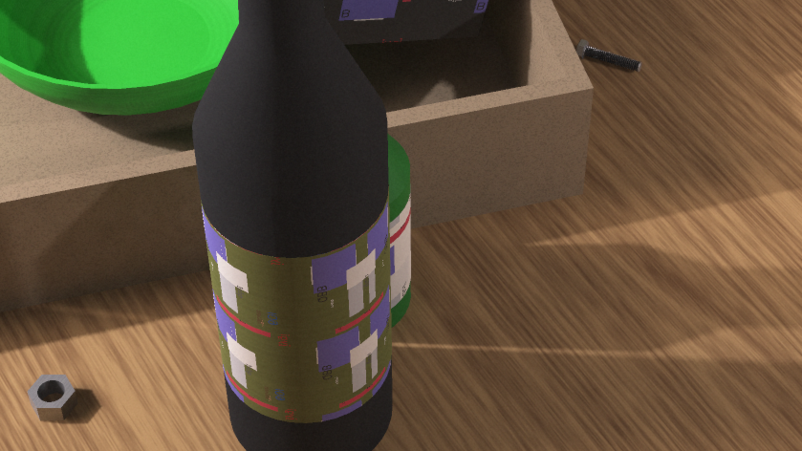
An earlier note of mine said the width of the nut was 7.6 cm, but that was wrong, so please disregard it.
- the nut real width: 2.2 cm.
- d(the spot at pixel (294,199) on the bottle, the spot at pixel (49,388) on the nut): 22.4 cm.
